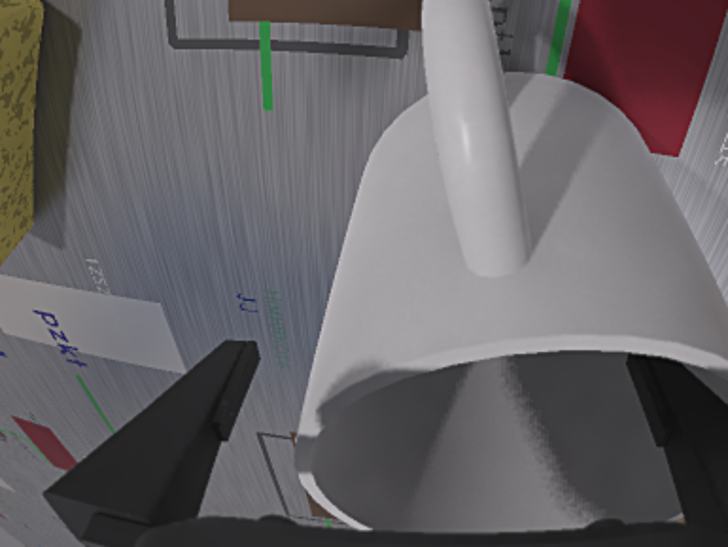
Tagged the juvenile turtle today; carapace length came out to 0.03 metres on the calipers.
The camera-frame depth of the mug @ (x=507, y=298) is 0.07 metres.
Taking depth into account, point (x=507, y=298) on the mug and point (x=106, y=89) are 0.14 metres apart.
